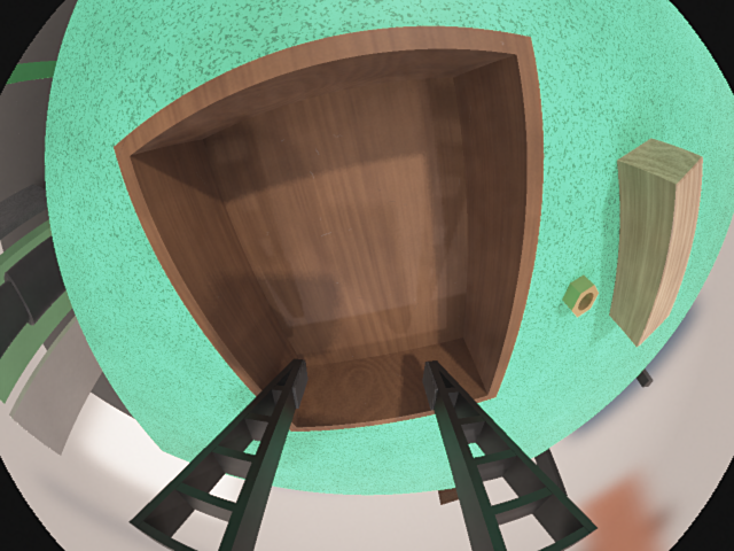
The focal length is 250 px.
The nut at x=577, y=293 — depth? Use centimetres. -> 13.4 cm.
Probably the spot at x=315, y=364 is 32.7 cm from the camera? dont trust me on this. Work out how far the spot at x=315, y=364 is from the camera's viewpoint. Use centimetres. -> 16 cm.
